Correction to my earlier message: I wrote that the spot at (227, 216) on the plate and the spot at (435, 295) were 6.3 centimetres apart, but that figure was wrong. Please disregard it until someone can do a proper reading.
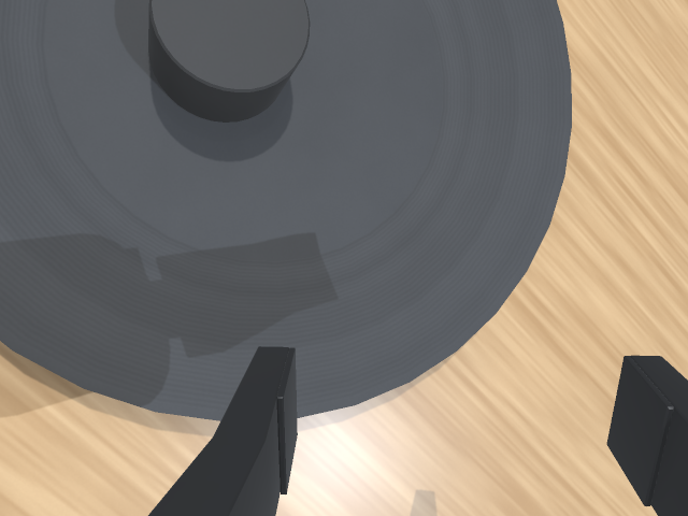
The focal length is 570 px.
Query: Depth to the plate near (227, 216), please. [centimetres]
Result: 21.1
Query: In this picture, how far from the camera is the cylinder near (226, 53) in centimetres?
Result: 18.2
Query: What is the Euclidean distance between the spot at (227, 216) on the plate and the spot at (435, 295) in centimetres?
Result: 8.6
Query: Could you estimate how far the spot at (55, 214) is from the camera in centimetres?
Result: 18.7
